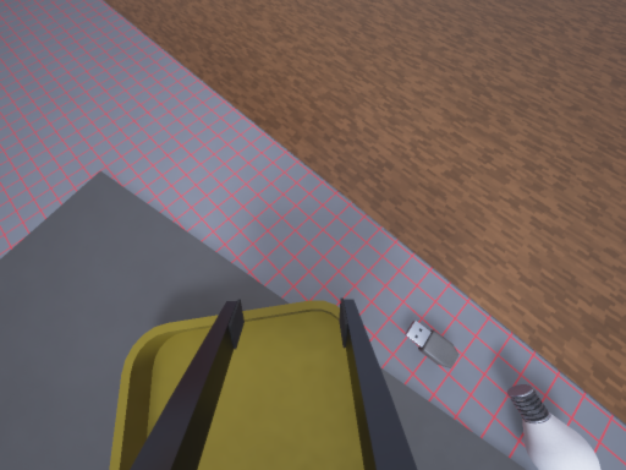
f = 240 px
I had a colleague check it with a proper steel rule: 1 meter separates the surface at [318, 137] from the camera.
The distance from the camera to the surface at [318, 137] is 1 meter.
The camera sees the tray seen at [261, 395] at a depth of 0.15 meters.
